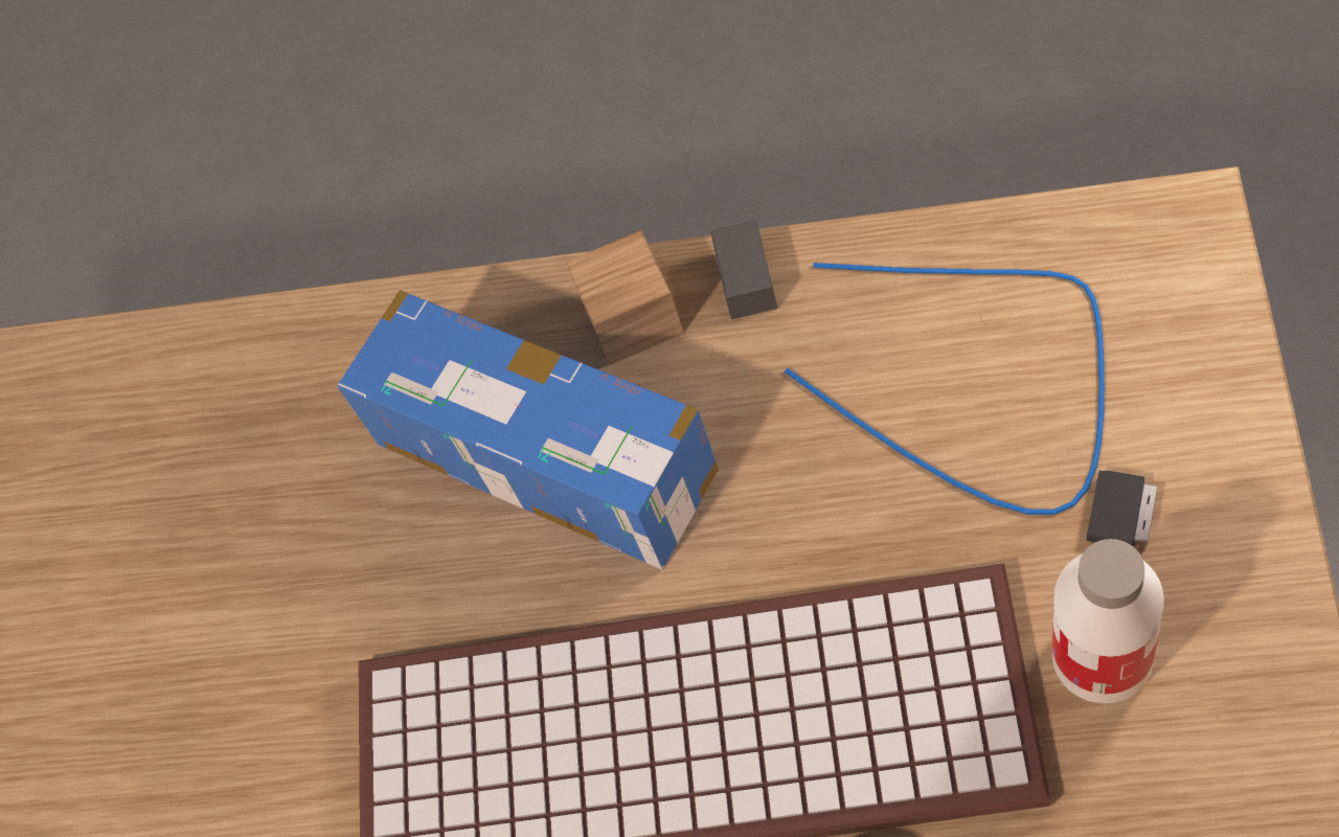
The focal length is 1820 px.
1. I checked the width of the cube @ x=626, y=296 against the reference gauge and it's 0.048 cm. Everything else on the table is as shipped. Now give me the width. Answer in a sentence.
0.048 cm can't be right. It looks like about 0.048 m.
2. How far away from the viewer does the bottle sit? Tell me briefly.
Approximately 0.857 m.
